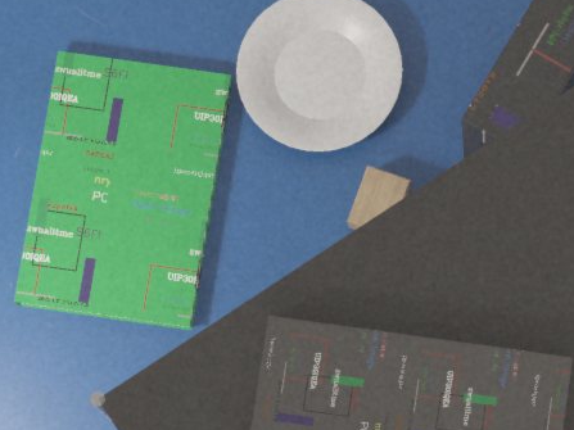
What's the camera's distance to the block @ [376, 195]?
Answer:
The camera is 2.39m from the block @ [376, 195].
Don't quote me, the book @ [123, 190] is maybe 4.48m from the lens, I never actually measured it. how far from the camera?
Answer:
Approximately 2.42m.
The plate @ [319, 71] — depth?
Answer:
The depth is 2.44m.
